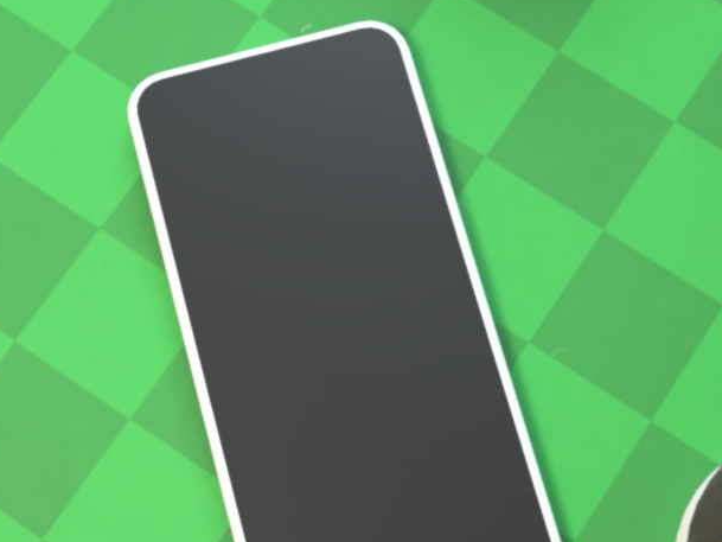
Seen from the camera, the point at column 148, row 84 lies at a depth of 41 cm.
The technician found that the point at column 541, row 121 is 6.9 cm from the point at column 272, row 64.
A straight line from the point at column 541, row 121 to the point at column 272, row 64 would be 6.9 cm long.
